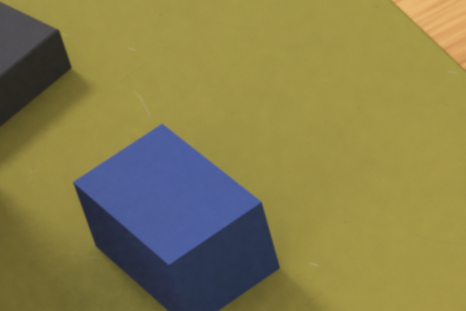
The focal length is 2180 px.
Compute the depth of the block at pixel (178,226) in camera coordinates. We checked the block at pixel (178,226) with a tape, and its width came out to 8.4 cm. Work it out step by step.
Actual size ≈ 8.4 cm, as given
Edges: (107, 160), (250, 288)
Size in the image = sqrt((250 - 107)^2 + (288 - 160)^2) = 192 px
Distance = focal length * actual size / size in the image = 2180 * 8.4 / 192 = 95.4 cm
